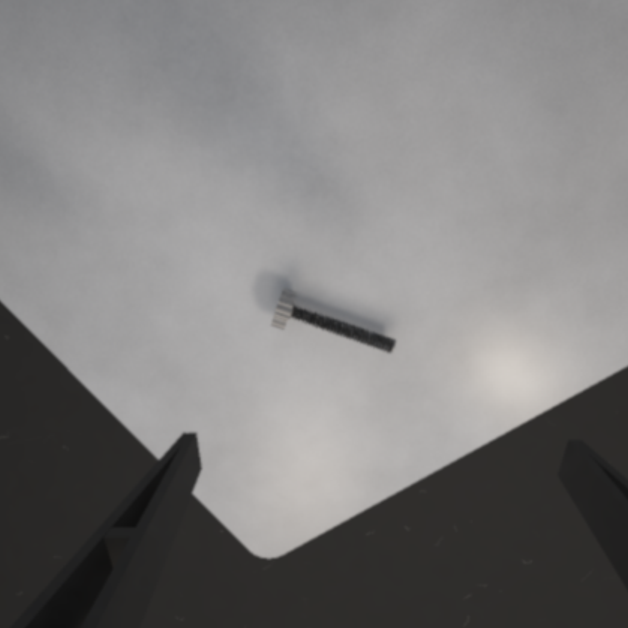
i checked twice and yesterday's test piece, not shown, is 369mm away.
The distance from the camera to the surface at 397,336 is 163mm.
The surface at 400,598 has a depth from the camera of 202mm.
